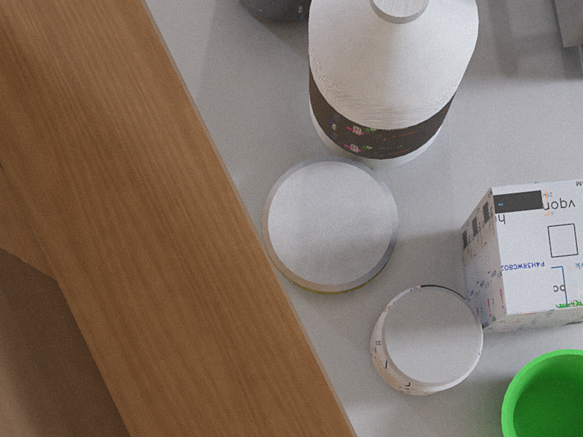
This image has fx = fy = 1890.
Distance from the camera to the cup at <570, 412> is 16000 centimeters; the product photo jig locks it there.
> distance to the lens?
I think there's been a mix-up: it looks like 118.1 centimeters, not 16000 centimeters.
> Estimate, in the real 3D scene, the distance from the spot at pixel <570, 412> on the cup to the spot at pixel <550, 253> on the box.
21.8 centimeters
